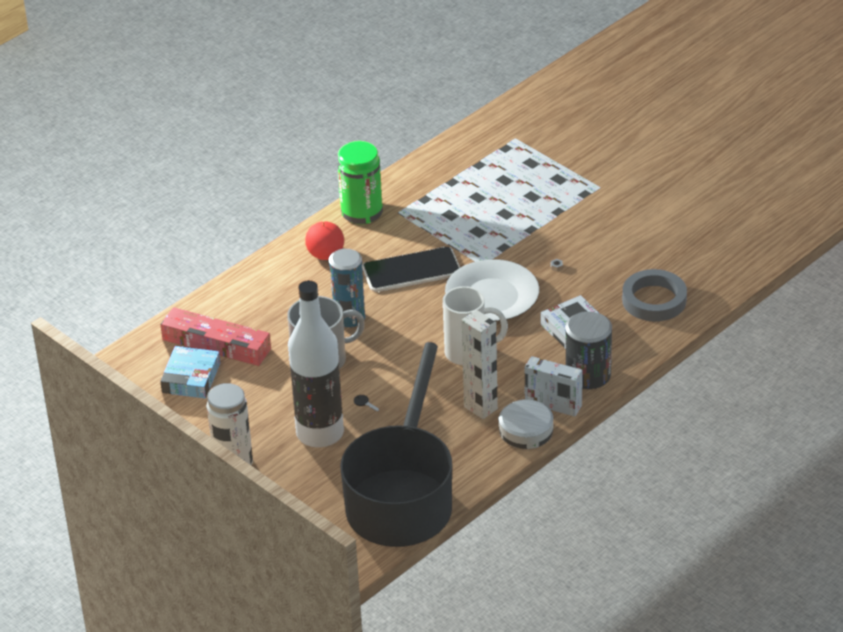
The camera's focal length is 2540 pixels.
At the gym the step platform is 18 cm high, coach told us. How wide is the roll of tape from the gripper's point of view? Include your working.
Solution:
Distance ~ 422.7 cm
Endpoints: (623, 295), (686, 295)
Apparent size = 686 - 623 = 63 px
True size = distance * apparent size / focal length = 422.7 * 63 / 2540 = 10.5 cm
